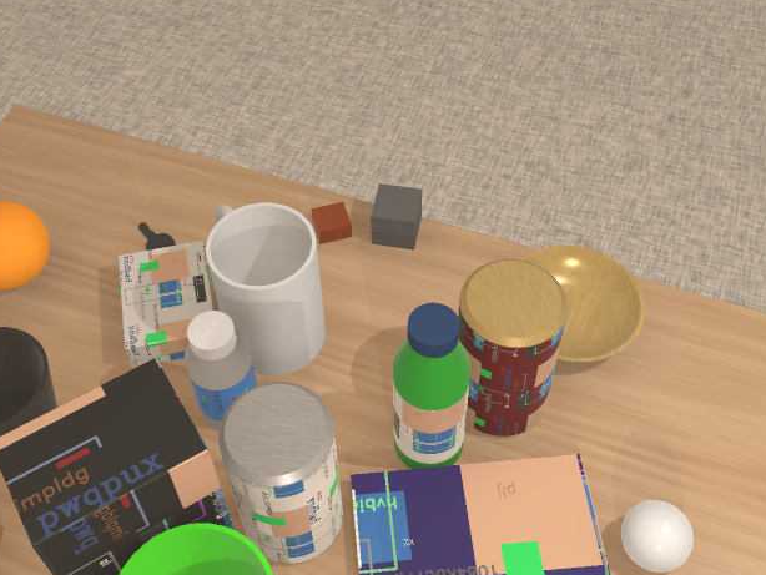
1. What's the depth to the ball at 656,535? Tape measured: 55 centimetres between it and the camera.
55 centimetres
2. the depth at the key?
~74.3 centimetres
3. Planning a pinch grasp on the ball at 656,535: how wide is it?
~3.8 centimetres
